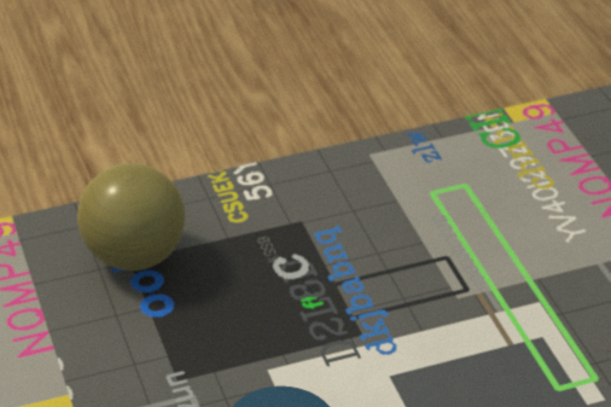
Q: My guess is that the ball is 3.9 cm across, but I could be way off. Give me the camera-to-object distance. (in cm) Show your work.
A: Actual size ≈ 4.2 cm
Endpoints: (77, 216), (184, 216)
Size in pixels = 184 - 77 = 107 px
Focal length ≈ 1520 px
Depth = focal length · actual size / size in pixels = 1520 · 4.2 / 107 = 59.7 cm
